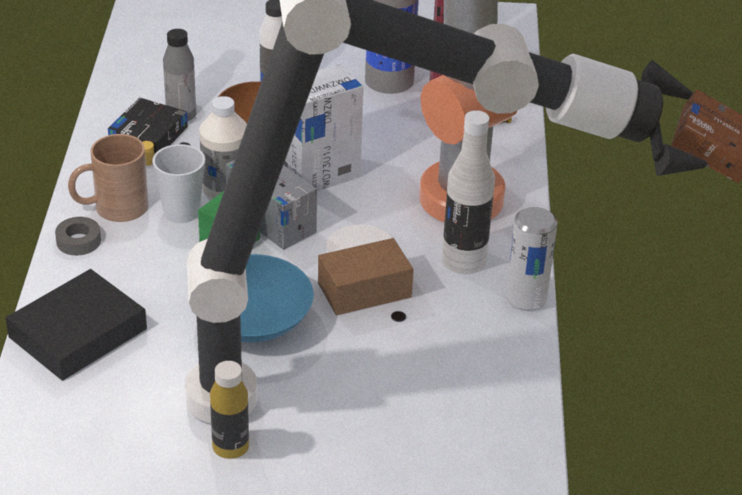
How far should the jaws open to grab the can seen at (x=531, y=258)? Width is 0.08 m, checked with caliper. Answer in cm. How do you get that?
True size ≈ 8.0 cm (given)
So the width is 8.0 cm.
